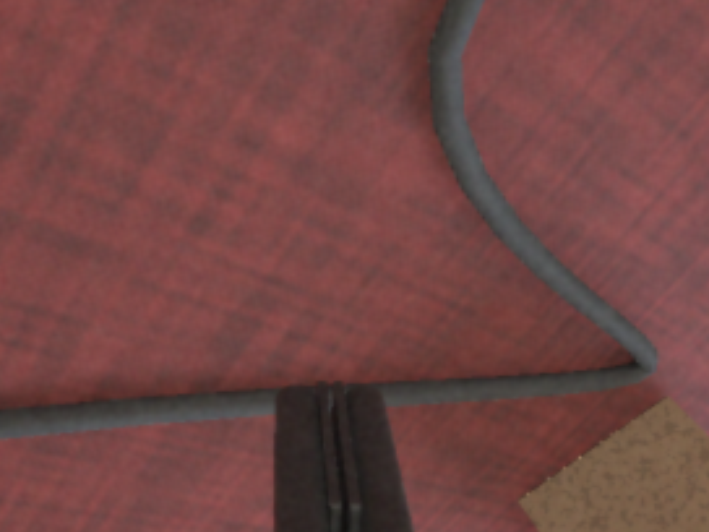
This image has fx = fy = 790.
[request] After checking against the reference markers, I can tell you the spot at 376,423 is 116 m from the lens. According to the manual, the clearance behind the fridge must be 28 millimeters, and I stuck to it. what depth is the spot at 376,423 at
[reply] Roughly 116 millimeters. The 116 m figure must have the wrong number or unit.
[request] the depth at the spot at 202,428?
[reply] Estimated at 200 millimeters.
